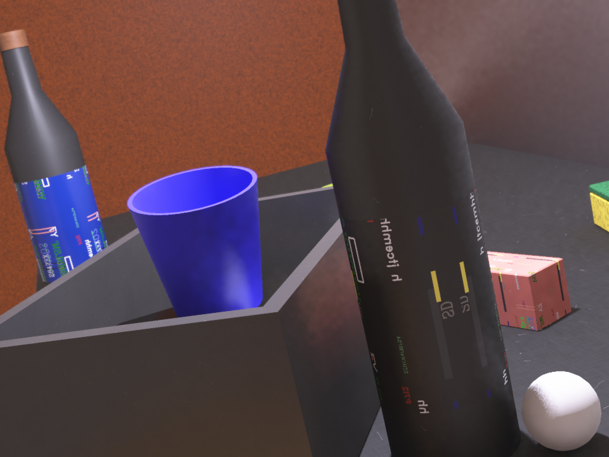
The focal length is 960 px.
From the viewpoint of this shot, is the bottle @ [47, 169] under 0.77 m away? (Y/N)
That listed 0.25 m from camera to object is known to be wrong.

N.

